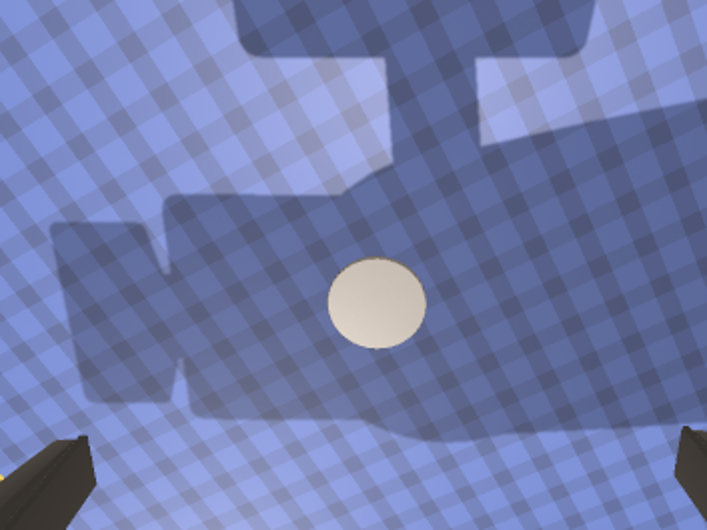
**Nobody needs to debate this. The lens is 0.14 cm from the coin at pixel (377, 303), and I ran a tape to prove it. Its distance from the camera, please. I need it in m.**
I think there's been a mix-up: it looks like 0.145 meters, not 0.14 cm.

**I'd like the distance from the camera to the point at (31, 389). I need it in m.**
0.164 meters

